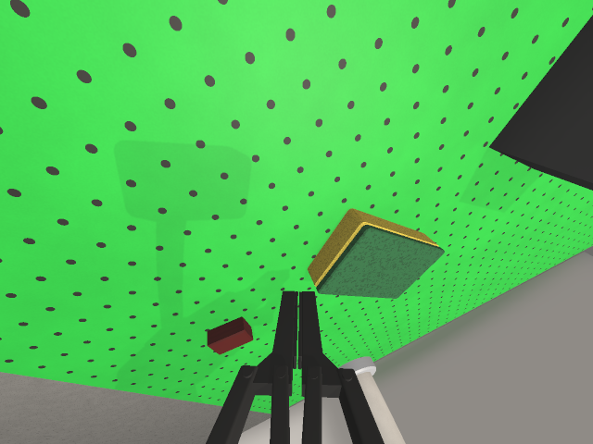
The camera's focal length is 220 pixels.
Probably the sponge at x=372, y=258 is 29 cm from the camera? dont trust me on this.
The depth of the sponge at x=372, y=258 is 16.8 cm.
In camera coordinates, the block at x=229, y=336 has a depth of 19.6 cm.
